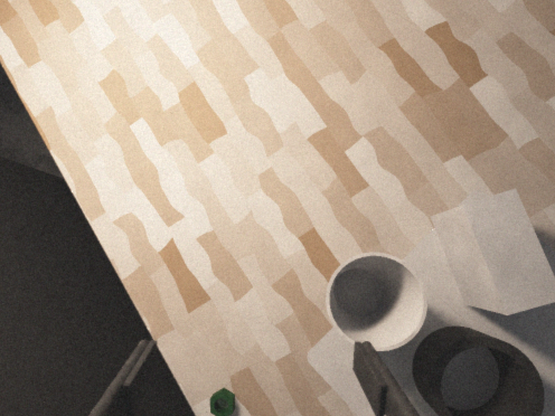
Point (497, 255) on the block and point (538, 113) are 196 millimeters apart.
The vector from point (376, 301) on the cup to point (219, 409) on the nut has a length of 213 millimeters.
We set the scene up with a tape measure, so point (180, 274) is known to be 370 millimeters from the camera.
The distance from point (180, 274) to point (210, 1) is 356 millimeters.
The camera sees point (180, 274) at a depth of 370 millimeters.
